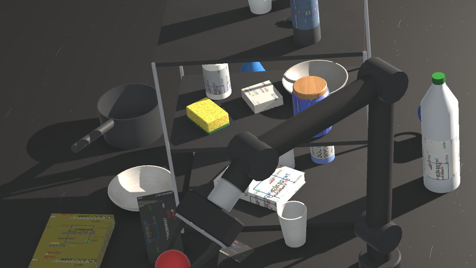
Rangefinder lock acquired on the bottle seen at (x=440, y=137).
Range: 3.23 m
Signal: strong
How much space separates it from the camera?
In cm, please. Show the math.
Depth: about 323.0 cm (as stated)
No estimate is needed, so the answer is 323.0 cm.
